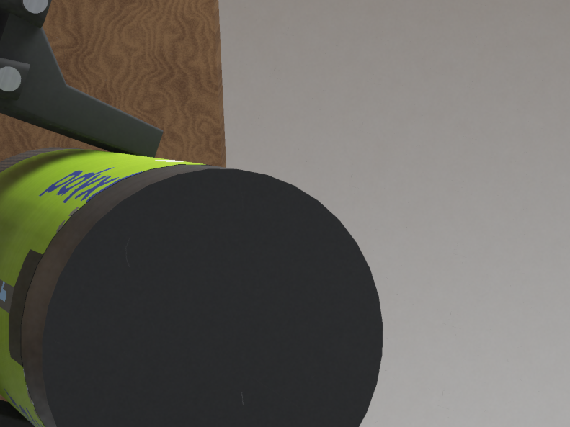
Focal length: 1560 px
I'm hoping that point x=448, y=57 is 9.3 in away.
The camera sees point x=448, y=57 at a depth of 100.9 in.
